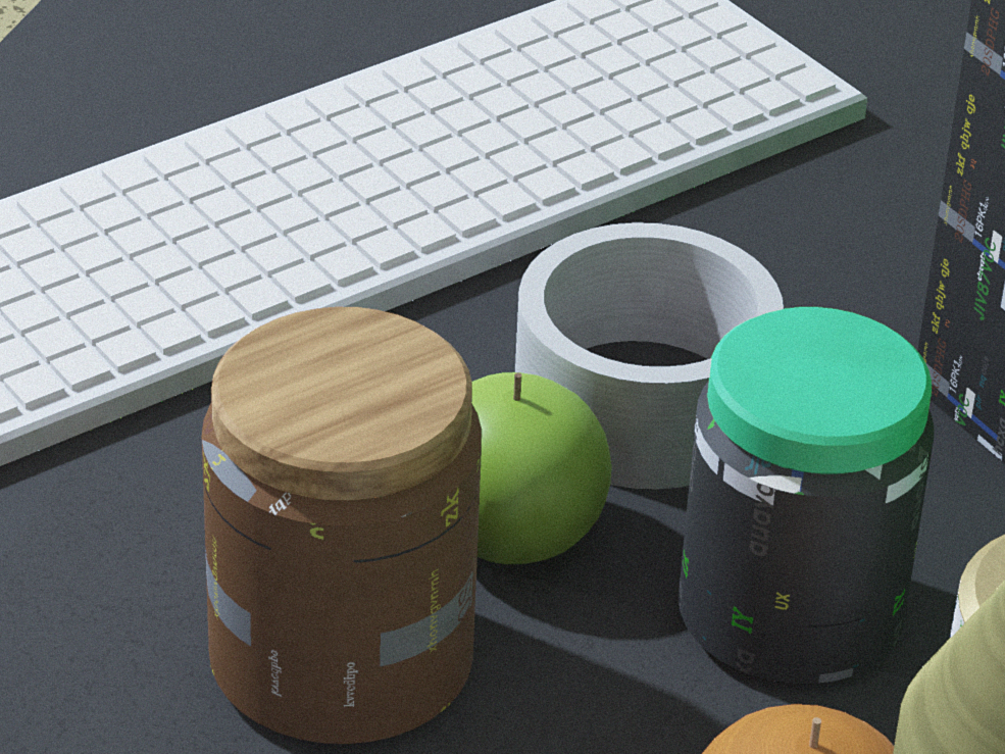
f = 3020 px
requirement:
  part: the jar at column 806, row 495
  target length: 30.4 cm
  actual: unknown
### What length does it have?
12.2 cm

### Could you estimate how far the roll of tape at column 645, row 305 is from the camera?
111.9 cm

